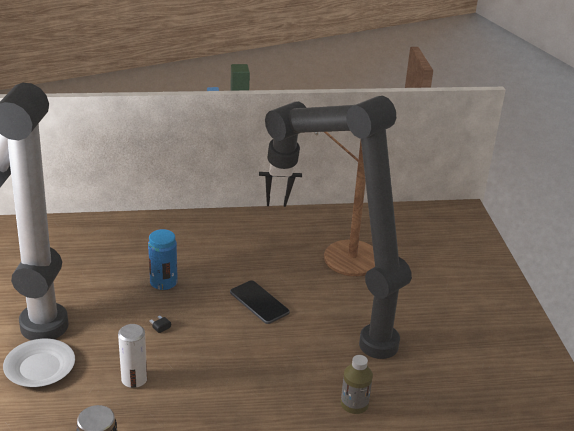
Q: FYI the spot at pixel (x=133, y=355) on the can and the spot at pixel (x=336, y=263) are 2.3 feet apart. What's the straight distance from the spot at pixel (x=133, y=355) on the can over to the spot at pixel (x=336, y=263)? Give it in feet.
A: 2.3 feet
